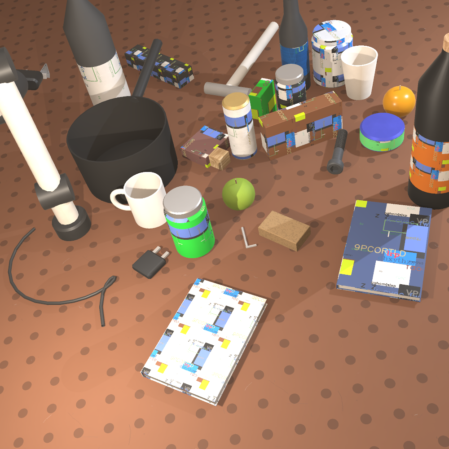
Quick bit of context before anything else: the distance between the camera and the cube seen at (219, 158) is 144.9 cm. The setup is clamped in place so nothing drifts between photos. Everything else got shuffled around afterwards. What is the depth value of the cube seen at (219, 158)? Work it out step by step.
Distance ≈ 144.9 cm (from the question)
There's nothing to calculate: the depth is 144.9 cm.
